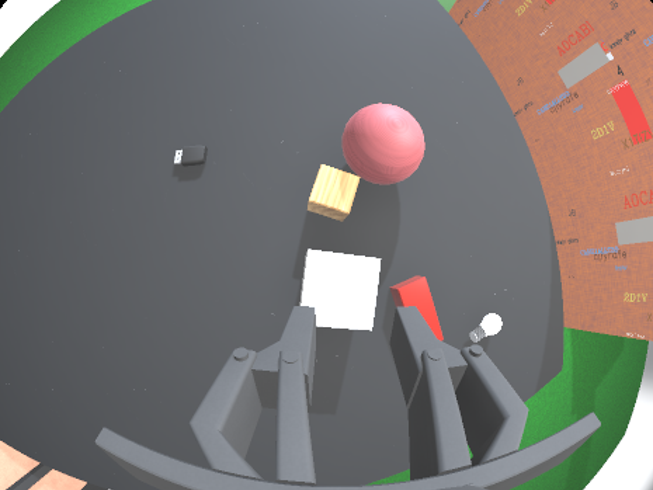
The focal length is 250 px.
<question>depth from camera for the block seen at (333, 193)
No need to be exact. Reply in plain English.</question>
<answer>About 20 cm from the camera.</answer>
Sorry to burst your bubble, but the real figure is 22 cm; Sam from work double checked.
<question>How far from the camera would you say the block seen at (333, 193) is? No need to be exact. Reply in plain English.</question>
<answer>It's 22 cm away.</answer>
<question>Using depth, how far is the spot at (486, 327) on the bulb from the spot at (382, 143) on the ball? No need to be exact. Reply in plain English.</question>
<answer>Straight line: 23 cm.</answer>
